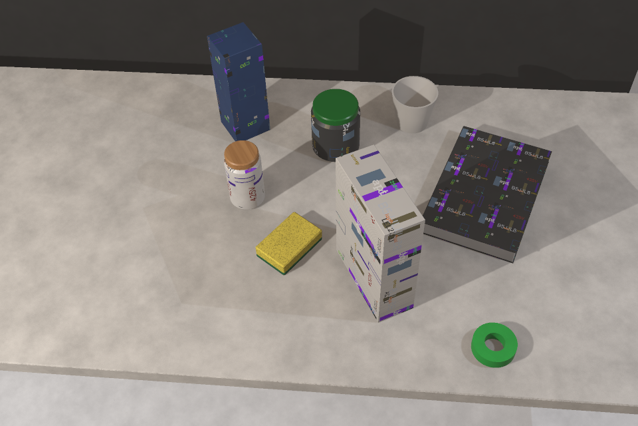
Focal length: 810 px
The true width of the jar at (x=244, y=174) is 2.4 inches.
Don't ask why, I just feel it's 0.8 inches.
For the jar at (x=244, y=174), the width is 2.4 inches.
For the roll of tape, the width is 2.7 inches.
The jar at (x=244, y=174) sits 53.5 inches from the camera.
